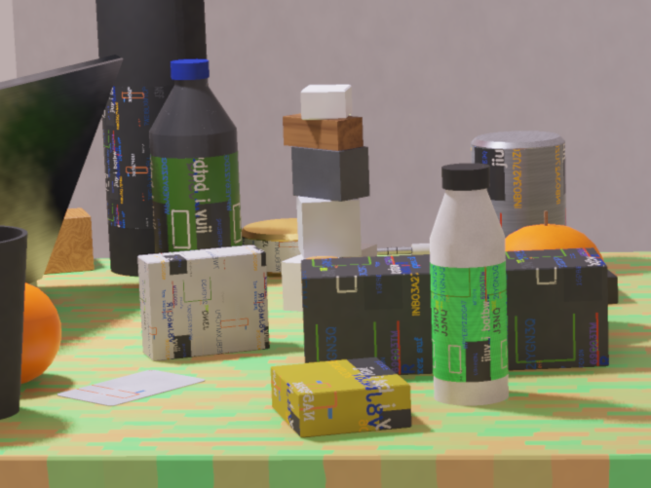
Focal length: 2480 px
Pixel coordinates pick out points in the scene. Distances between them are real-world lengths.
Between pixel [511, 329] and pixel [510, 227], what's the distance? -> 0.3 m
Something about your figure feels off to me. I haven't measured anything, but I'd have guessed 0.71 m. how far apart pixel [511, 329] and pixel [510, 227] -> 0.3 m
